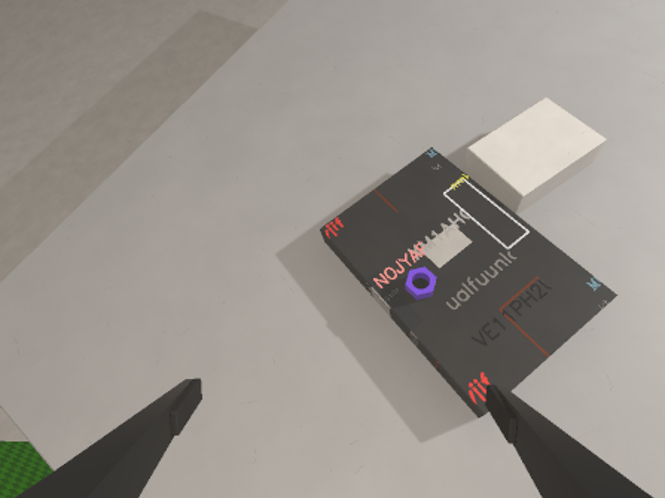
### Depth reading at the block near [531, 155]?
12.2 inches.

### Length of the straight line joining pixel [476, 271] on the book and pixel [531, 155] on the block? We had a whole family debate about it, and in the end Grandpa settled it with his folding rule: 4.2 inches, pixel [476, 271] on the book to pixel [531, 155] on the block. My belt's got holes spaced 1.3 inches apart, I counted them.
4.2 inches.

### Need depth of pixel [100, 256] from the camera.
14.7 inches.

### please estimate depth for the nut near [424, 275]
11.1 inches.

